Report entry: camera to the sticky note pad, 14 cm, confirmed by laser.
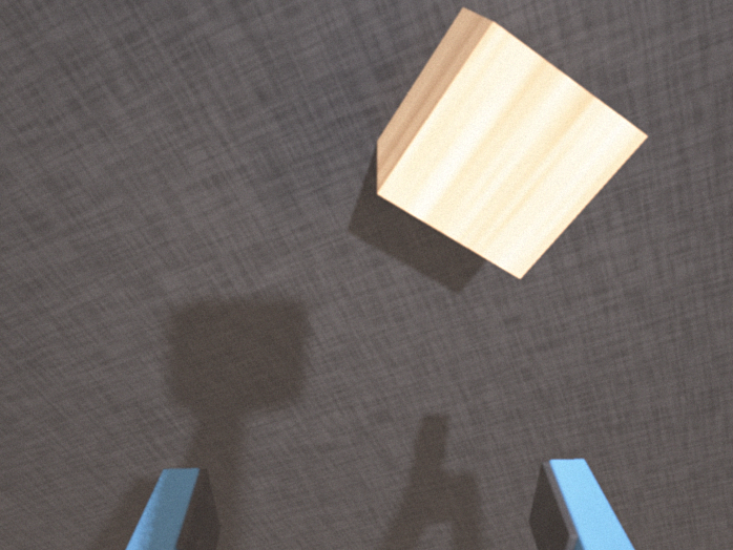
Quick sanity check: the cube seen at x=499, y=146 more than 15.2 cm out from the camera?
no

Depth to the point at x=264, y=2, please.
13.9 cm

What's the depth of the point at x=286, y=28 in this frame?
14.2 cm

